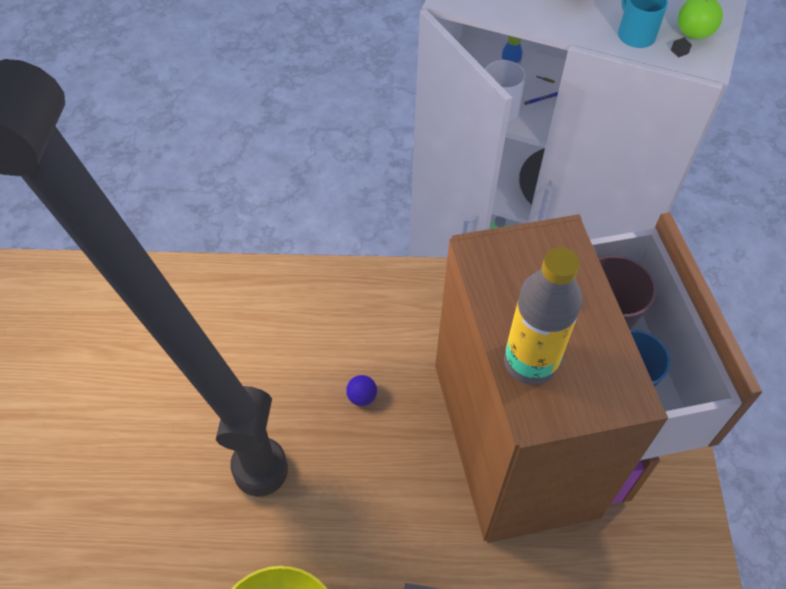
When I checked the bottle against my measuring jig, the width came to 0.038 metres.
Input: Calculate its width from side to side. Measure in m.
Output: 0.038 metres
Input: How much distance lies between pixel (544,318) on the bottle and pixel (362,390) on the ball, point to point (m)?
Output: 0.316 metres
